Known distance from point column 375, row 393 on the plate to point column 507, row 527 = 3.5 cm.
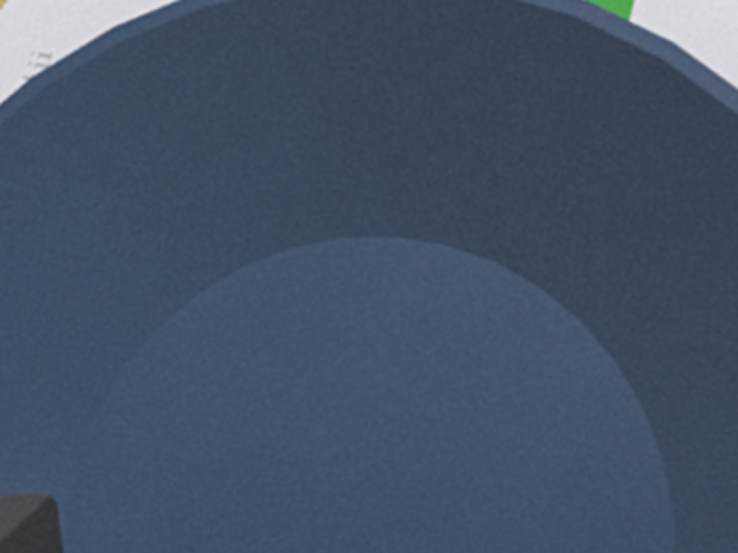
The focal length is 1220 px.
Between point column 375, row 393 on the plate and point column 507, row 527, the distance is 3.5 cm.
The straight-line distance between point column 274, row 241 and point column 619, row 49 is 7.5 cm.
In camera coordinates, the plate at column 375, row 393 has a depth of 22.6 cm.
